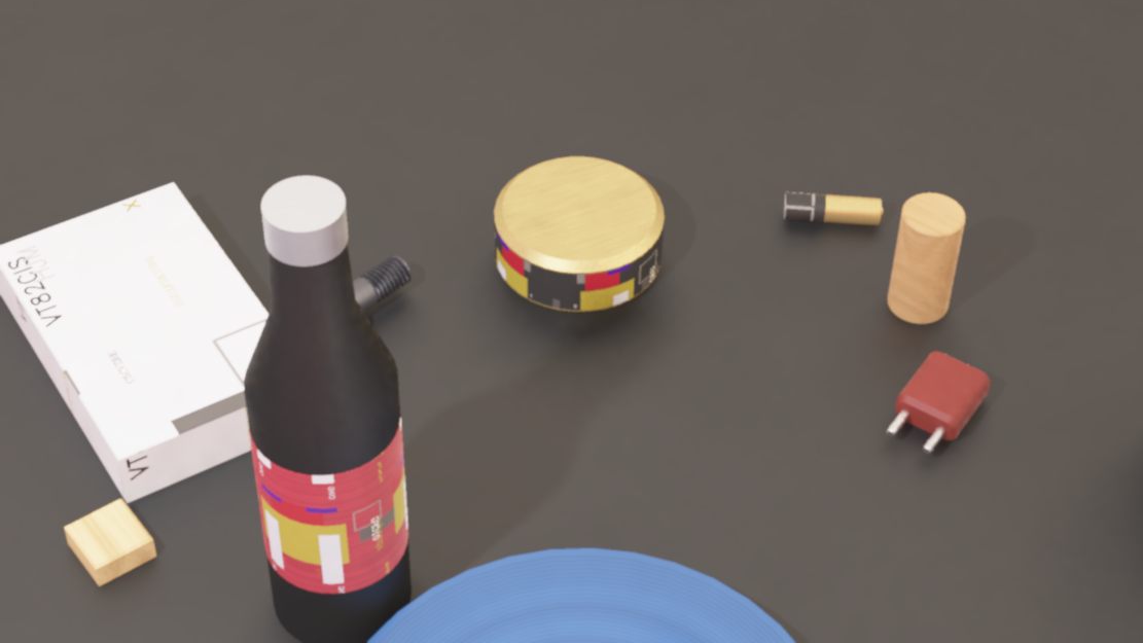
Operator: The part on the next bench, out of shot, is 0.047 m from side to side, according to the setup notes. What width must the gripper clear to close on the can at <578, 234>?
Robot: 0.083 m
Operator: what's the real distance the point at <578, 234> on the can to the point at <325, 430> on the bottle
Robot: 0.265 m
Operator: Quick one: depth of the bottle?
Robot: 0.807 m
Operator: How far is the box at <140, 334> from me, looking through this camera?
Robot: 0.989 m
